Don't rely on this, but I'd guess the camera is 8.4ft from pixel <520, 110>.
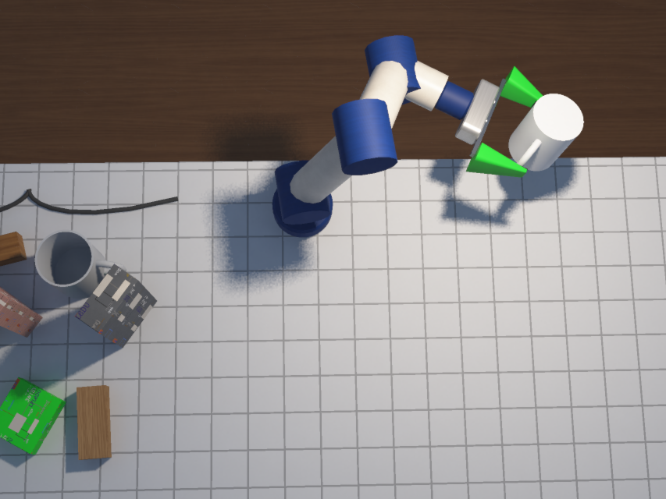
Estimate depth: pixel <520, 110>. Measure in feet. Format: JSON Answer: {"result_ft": 7.5}
